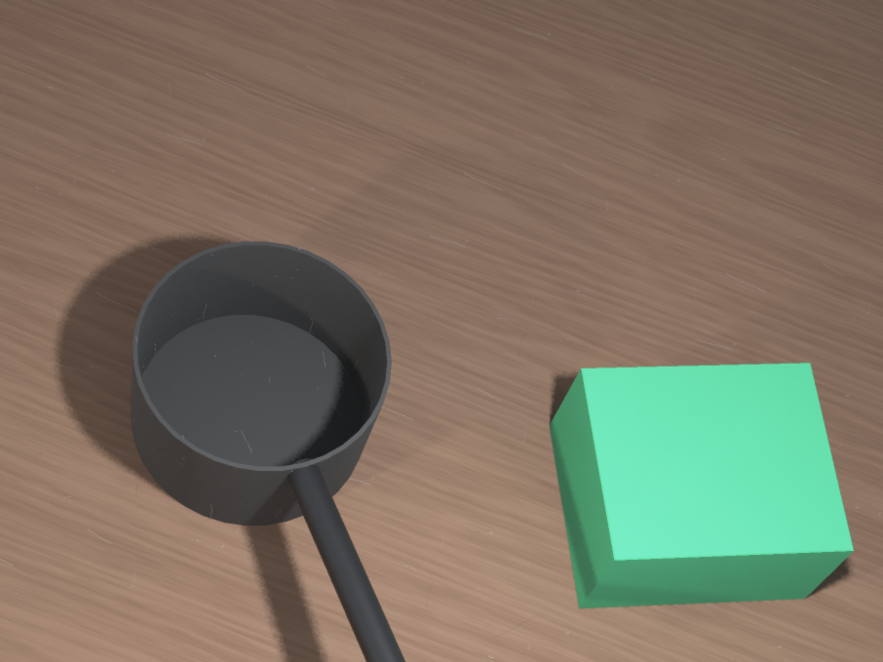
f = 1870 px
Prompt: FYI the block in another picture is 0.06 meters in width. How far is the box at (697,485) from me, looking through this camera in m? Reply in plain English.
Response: Estimated at 1.23 meters.

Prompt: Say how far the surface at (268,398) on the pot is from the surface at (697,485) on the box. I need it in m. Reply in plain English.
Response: Roughly 0.3 meters in a straight line.

